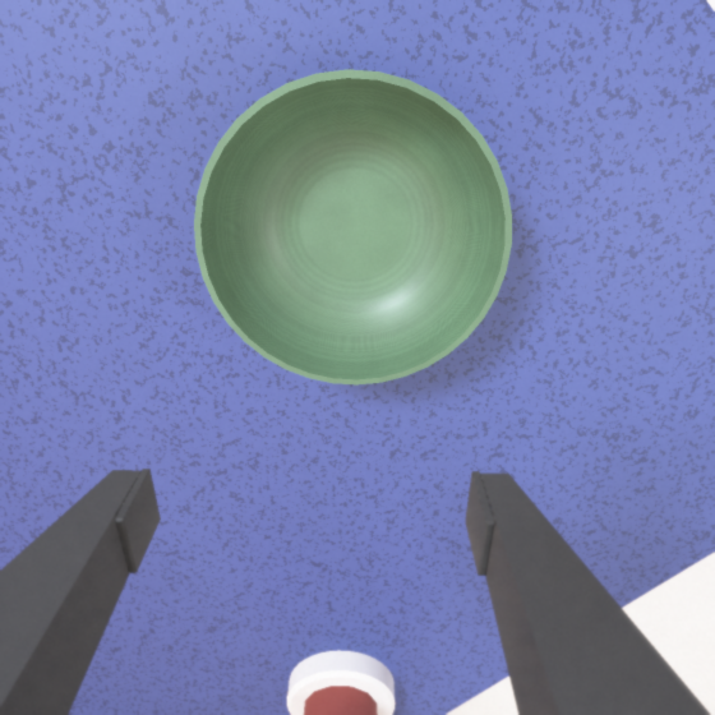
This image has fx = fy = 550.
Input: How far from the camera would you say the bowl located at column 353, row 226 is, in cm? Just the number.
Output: 28.6
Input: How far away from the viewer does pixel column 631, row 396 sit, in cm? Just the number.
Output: 33.6
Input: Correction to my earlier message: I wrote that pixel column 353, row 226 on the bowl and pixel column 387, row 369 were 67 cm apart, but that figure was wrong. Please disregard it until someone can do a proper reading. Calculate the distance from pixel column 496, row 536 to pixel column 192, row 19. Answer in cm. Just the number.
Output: 25.6
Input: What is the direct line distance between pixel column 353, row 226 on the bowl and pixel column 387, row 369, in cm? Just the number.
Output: 7.7
